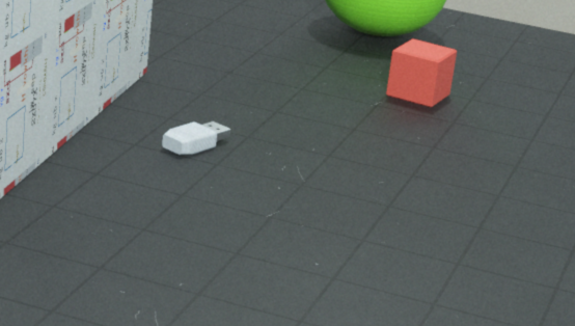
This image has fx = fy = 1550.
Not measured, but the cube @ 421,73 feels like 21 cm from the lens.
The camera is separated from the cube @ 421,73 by 83 cm.
